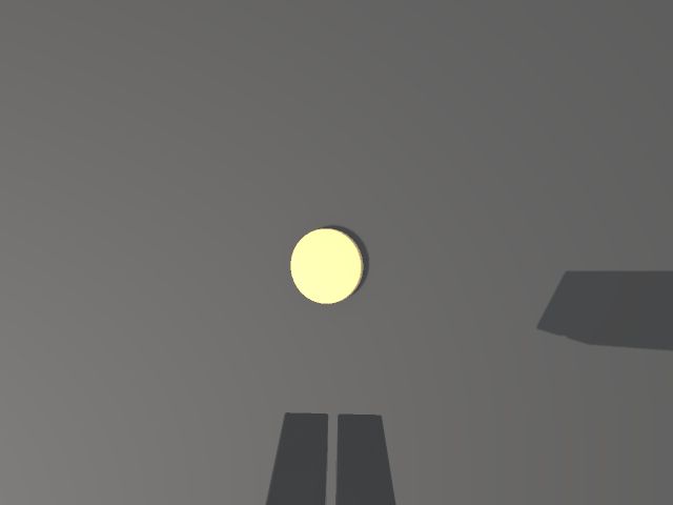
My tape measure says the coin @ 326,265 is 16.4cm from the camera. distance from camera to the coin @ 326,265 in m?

0.164 metres.

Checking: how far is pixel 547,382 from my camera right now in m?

0.148 metres.

